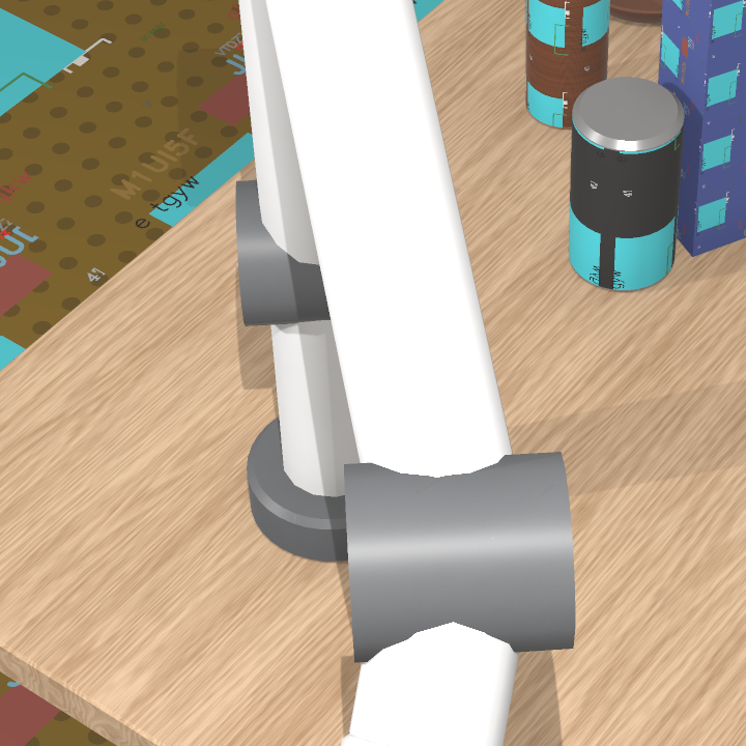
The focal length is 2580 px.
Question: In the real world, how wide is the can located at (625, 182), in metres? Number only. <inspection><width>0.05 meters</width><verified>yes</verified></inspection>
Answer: 0.05

